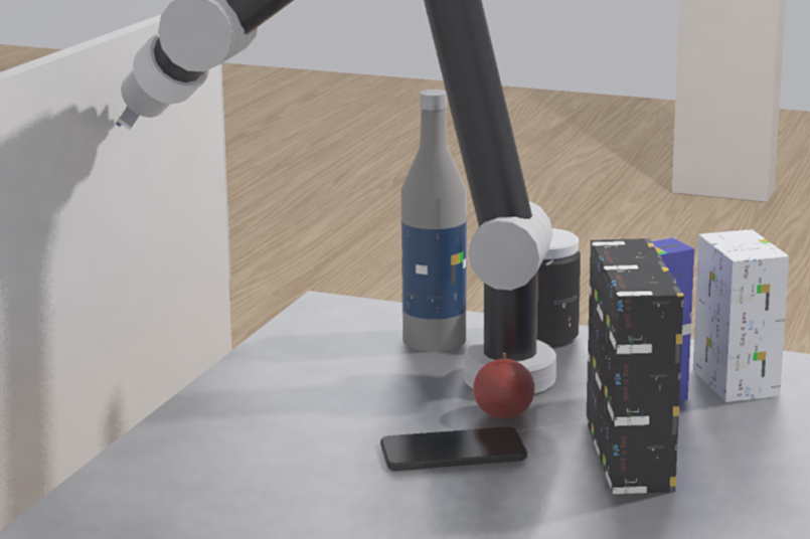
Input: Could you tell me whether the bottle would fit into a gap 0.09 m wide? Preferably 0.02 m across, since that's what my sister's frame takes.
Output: yep
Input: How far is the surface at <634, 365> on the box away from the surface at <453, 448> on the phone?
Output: approx 0.23 m
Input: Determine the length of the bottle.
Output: 0.31 m.
